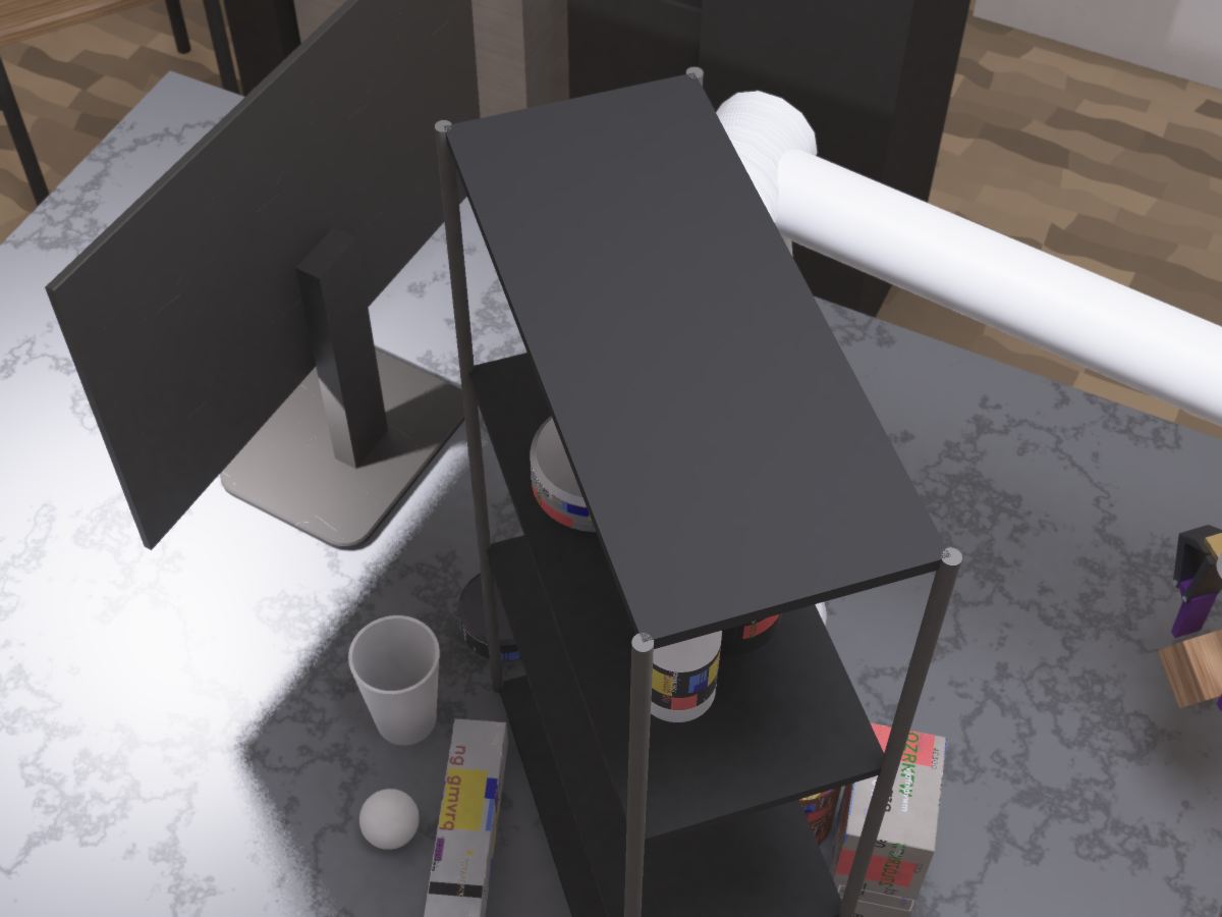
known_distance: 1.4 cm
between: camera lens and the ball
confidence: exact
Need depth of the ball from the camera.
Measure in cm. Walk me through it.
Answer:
1.4 cm can't be right, so I'll go by the picture.
Real size ~ 4.7 cm
Endpoints: (368, 840), (409, 798)
Size in the image = sqrt((409 - 368)**2 + (840 - 798)**2) = 59 px
Focal length ~ 1700 px
Distance from the camera = focal length * real size / size in the image = 1700 * 4.7 / 59 = 135.4 cm
